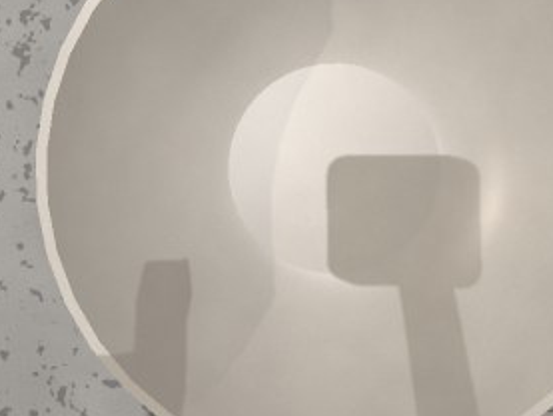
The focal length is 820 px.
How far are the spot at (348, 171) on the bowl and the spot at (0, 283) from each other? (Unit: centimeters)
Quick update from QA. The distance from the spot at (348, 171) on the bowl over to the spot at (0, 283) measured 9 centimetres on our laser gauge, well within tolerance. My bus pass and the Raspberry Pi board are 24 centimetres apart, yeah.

Based on your figure, 9 centimetres.

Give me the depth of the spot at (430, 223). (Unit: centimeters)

The depth is 19.2 centimetres.

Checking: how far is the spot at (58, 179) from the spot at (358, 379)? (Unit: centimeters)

I get 7.8 centimetres.

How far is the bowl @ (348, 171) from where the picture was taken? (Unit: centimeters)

19.3 centimetres.

